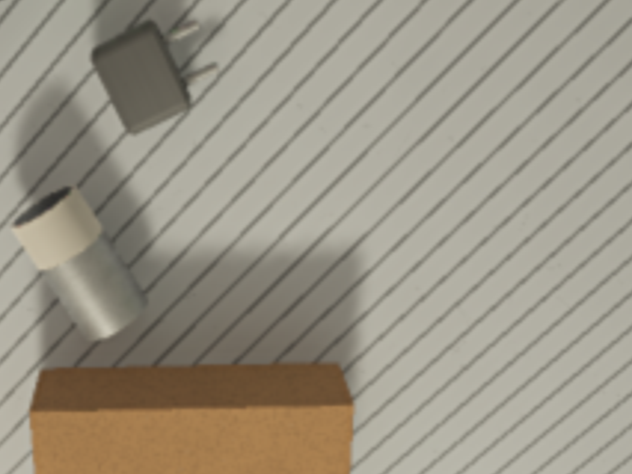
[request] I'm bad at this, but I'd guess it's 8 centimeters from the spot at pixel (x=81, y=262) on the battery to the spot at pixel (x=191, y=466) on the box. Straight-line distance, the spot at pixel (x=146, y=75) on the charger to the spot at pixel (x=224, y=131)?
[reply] 5 centimeters
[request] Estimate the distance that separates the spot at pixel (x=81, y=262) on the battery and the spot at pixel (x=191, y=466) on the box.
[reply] 11 centimeters
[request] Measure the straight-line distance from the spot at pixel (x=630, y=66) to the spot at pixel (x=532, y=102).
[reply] 4 centimeters
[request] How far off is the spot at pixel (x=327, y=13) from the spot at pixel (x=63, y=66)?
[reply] 11 centimeters
